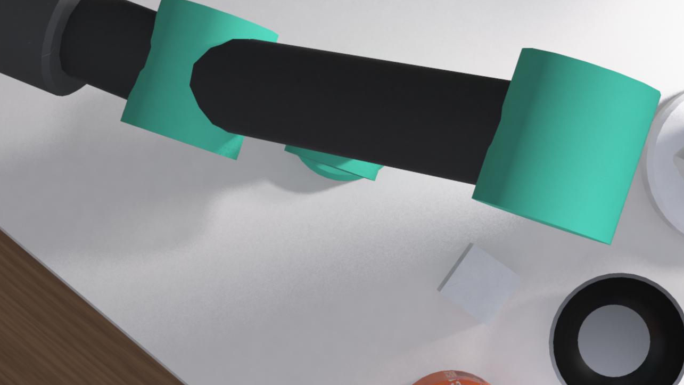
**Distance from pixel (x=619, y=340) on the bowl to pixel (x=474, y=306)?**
Roughly 0.12 m in a straight line.

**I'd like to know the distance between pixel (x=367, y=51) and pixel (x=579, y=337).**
~0.26 m

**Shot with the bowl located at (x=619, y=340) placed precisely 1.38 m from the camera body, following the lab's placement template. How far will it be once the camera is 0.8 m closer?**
That would be 0.58 m.

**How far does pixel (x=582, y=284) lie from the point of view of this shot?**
1.35 m.

